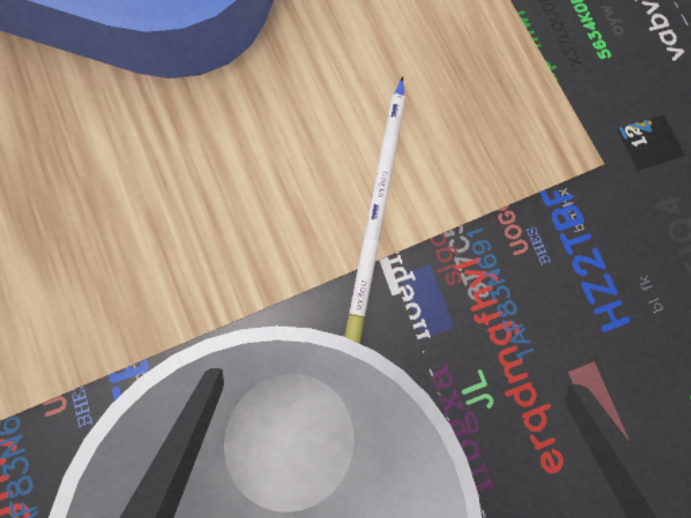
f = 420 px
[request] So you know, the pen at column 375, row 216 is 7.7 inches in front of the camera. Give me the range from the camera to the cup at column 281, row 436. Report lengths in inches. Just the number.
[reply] 7
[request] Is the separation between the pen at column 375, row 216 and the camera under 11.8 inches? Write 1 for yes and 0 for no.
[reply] 1
